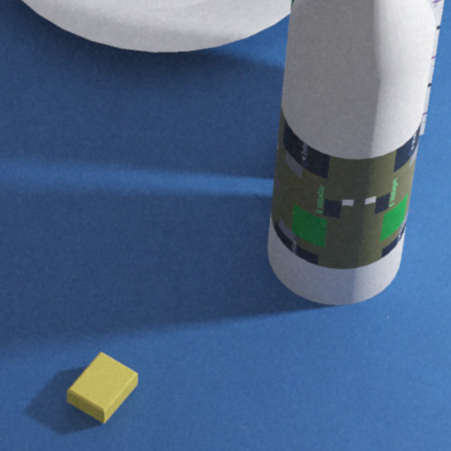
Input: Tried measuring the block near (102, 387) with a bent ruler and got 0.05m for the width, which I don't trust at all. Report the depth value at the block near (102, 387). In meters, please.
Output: 2.13m.
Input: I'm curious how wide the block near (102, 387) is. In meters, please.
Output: 0.04m.
